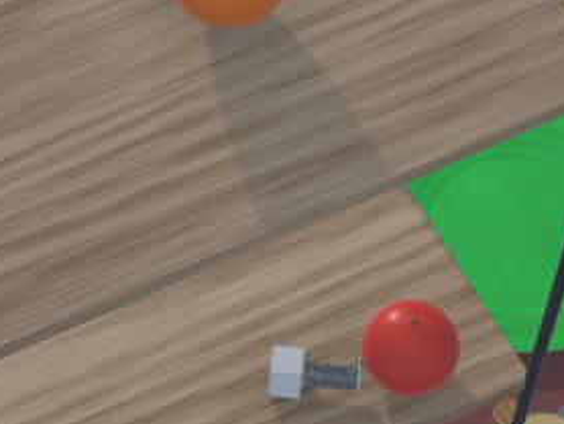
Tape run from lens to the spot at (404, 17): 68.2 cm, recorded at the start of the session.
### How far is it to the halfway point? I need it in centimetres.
34.1

